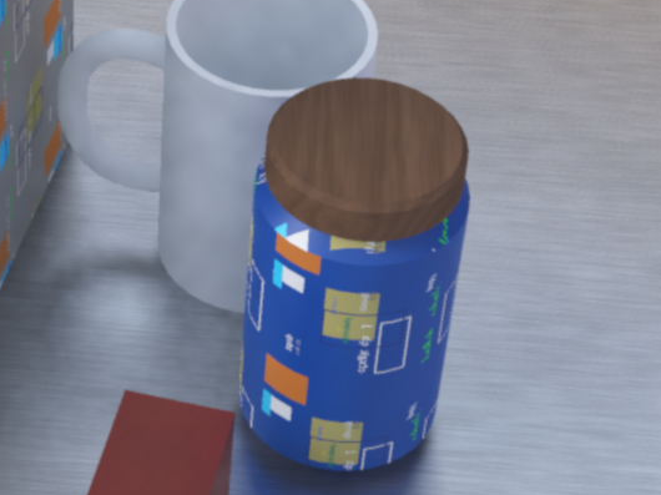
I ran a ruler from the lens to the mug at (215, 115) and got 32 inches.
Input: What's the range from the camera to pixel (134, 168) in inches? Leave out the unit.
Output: 34.8
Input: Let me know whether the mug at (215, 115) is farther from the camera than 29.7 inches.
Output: yes
